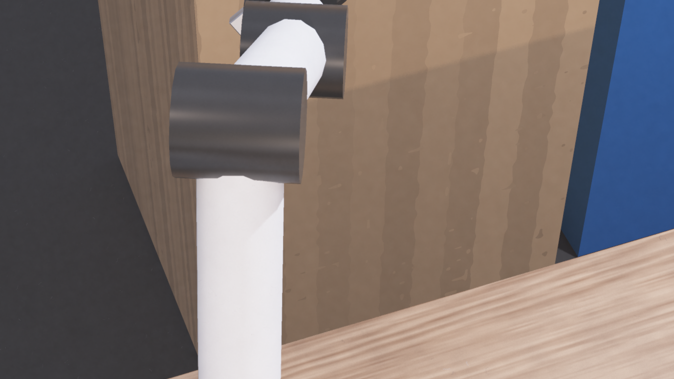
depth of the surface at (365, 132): 202.6 centimetres.
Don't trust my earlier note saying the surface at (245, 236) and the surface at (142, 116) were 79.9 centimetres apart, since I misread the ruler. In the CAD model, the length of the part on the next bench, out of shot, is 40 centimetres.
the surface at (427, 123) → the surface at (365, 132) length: 8.4 centimetres.
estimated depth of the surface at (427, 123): 205.7 centimetres.
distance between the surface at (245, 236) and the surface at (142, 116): 134.2 centimetres.
